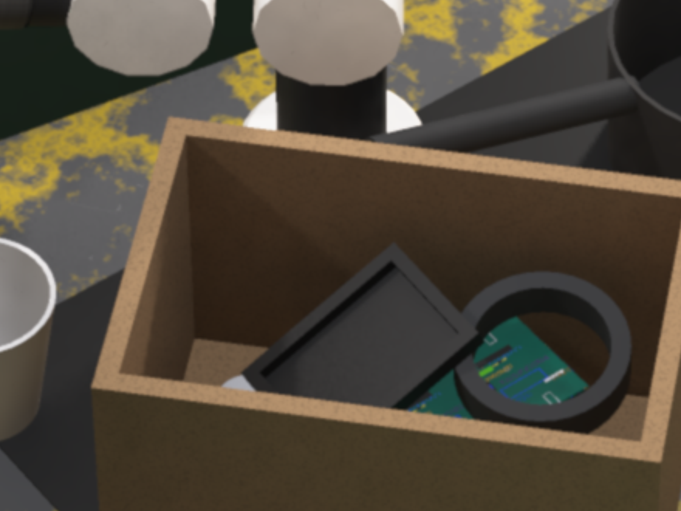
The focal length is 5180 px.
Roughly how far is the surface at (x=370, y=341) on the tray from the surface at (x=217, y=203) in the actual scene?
about 0.12m
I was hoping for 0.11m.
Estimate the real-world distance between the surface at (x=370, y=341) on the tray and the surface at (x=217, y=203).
about 0.12m
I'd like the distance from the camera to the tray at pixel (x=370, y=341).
about 2.82m
